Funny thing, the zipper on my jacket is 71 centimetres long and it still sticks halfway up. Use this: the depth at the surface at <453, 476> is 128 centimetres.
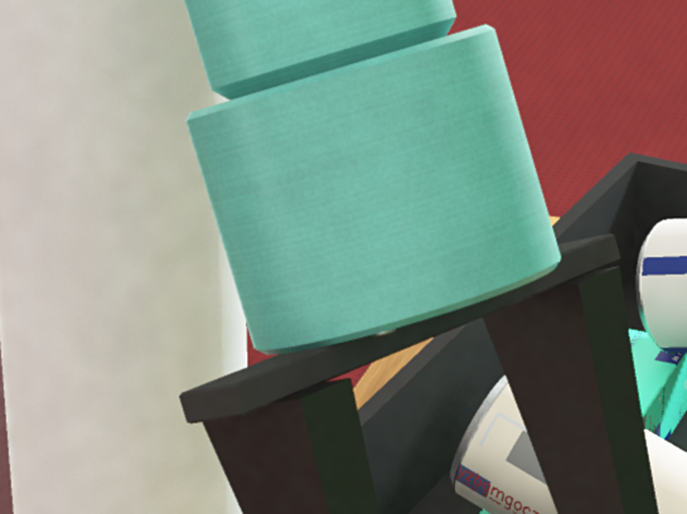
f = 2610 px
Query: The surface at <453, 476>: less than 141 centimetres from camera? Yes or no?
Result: Yes
